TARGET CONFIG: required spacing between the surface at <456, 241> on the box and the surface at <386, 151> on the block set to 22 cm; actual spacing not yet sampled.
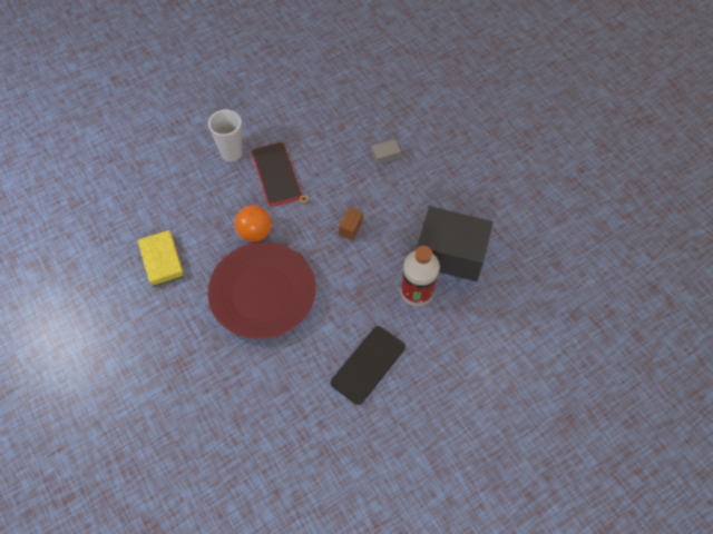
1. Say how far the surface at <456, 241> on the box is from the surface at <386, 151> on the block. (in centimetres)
around 29 cm
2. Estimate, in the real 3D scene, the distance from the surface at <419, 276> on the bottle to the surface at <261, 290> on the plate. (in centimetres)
around 32 cm
